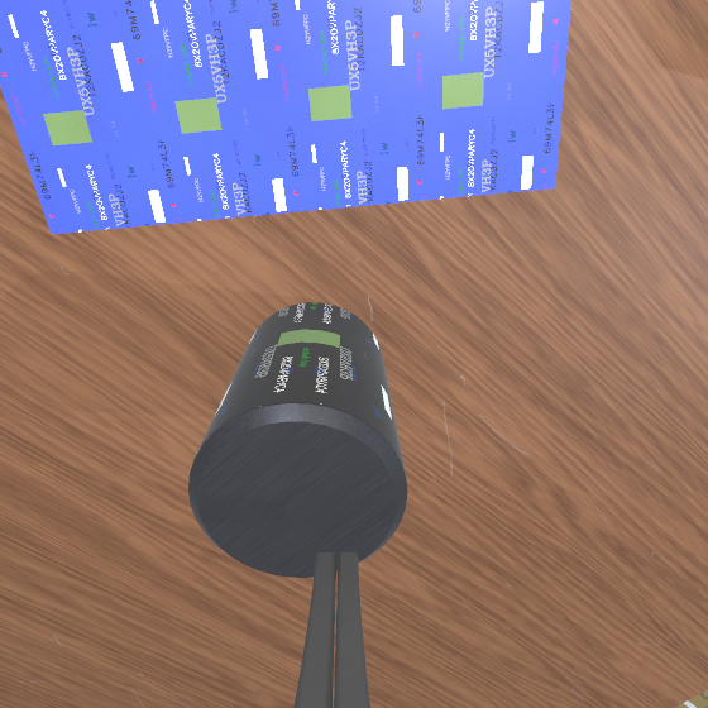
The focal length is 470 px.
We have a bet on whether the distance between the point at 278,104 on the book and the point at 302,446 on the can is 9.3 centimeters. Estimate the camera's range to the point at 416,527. 30.5 centimeters
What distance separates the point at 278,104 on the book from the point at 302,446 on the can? 14.1 centimeters
